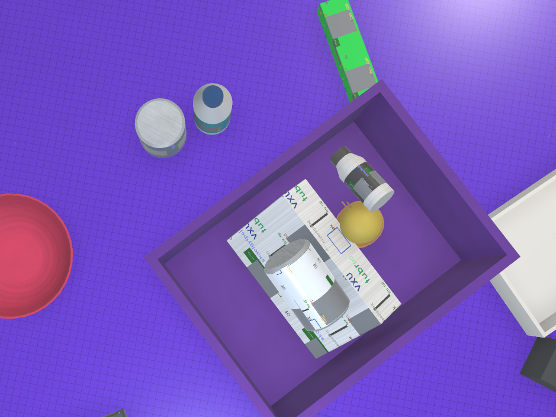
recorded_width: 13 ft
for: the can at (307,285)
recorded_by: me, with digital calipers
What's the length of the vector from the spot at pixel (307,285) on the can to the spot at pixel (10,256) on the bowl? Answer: That's roughly 1.6 ft.
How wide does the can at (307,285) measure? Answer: Roughly 0.2 ft. The 13 ft figure must have the wrong number or unit.
